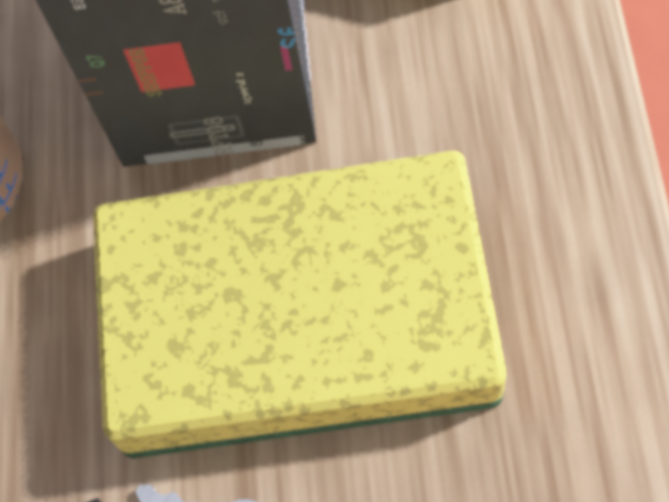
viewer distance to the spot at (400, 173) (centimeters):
35.8
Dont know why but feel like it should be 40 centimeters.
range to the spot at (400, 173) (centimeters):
35.8
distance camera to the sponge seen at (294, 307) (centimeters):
34.5
